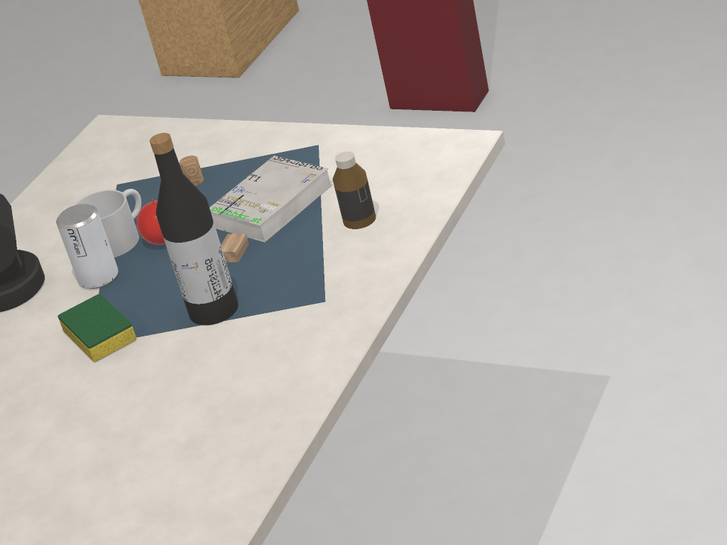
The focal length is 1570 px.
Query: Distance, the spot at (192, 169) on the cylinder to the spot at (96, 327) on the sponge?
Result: 0.43 meters
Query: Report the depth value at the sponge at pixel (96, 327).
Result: 2.31 meters
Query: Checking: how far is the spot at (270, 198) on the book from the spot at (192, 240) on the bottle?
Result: 0.31 meters
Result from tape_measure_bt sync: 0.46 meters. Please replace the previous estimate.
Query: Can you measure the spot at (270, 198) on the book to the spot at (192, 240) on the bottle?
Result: 0.46 meters
